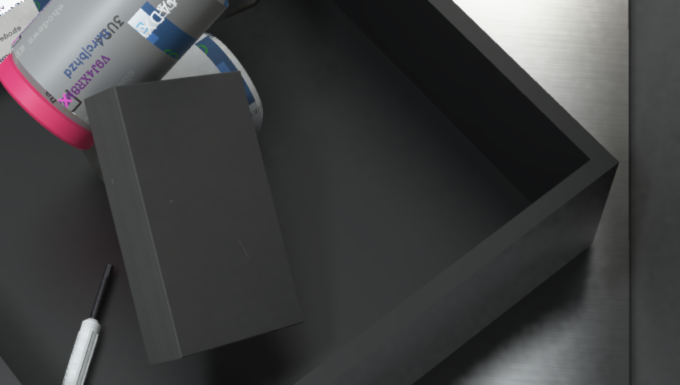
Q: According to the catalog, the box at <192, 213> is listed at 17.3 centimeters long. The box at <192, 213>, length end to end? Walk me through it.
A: True size = 17.3 cm (your figure)
No estimate is needed, so the answer is 17.3 cm.
